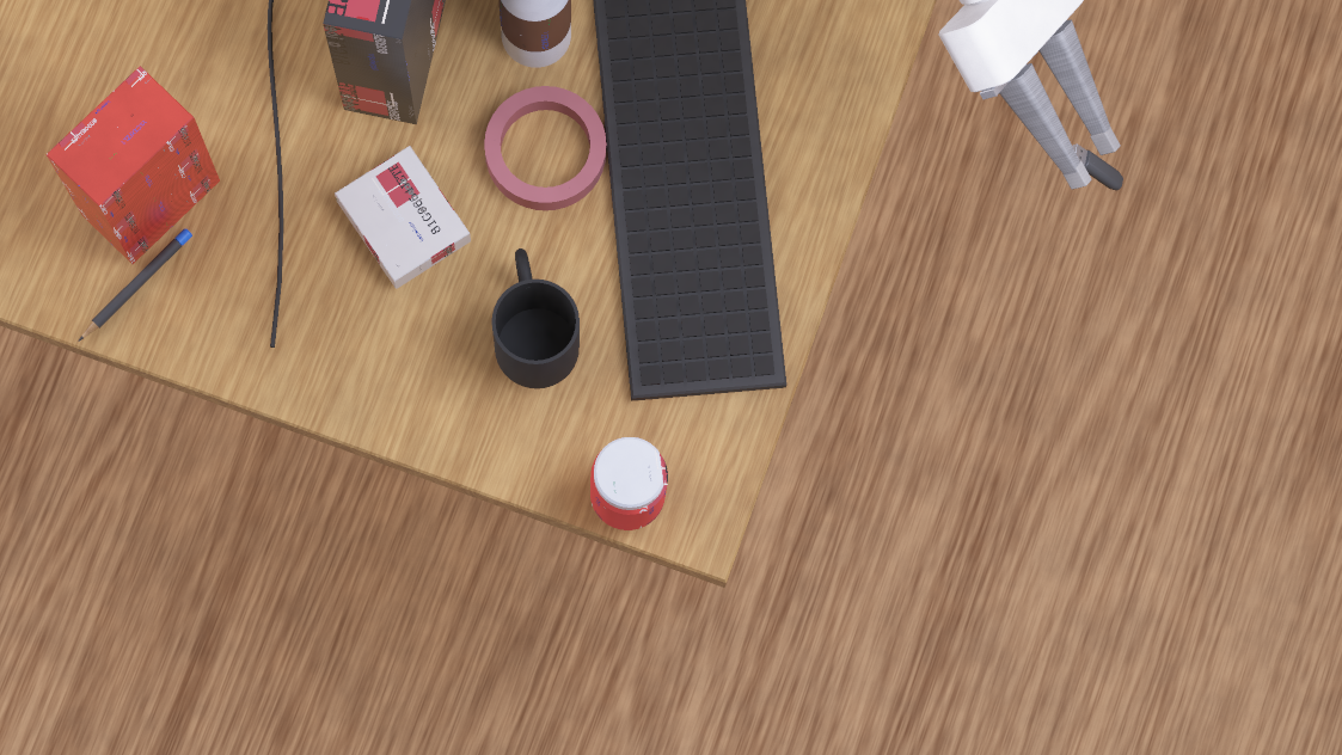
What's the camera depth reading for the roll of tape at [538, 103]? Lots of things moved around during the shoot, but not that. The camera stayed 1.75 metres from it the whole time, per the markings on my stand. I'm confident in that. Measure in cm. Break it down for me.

Distance = 175.0 cm (given)
There's nothing to calculate: the depth is 175.0 cm.
